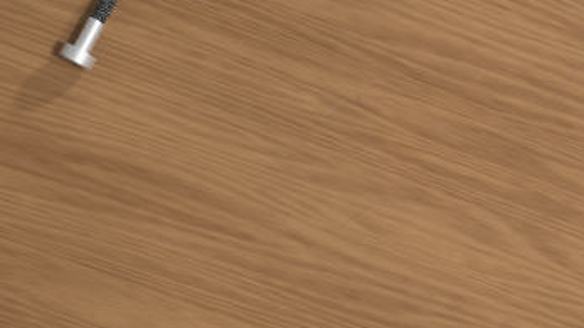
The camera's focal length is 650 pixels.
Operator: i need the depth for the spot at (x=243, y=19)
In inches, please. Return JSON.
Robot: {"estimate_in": 12.2}
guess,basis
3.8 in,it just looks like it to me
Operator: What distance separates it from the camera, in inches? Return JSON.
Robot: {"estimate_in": 12.2}
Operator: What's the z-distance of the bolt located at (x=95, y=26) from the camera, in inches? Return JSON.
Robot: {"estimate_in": 11.5}
